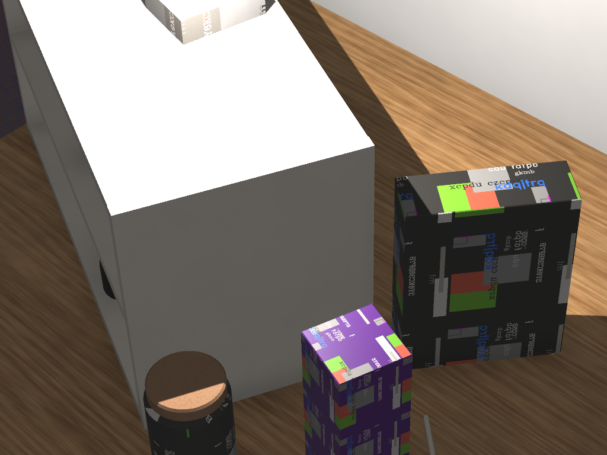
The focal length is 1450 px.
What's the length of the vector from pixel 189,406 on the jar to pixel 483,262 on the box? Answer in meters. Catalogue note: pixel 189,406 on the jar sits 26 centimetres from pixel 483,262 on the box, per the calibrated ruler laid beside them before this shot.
0.26

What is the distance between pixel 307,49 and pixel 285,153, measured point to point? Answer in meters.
0.13

